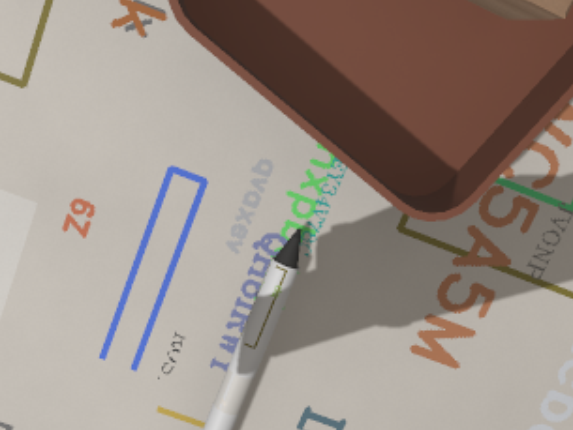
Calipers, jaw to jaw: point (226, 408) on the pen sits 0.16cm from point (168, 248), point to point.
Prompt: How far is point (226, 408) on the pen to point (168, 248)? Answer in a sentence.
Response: That 0.16cm doesn't fit this picture. I'd estimate 4.6cm.

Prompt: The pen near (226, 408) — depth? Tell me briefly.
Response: Estimated at 22.1cm.

